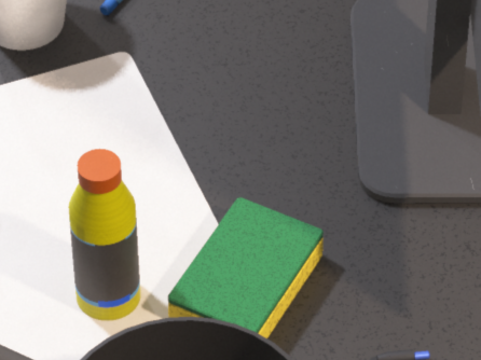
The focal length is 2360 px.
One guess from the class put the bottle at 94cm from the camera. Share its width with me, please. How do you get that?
Distance ≈ 162.0 cm
Opposite edges: (71, 237), (137, 232)
Span in the image = √((137 − 71)² + (237 − 232)²) = 66 px
Physical span = distance × span in the image / focal length = 162.0 × 66 / 2360 = 4.5 cm
